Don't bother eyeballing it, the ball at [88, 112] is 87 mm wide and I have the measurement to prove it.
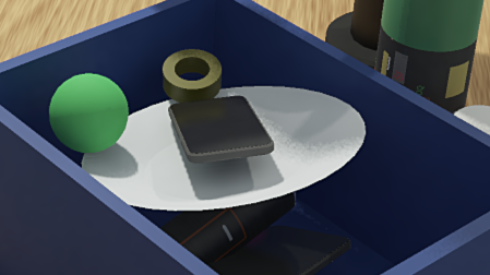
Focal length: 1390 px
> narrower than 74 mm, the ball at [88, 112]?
Nope.
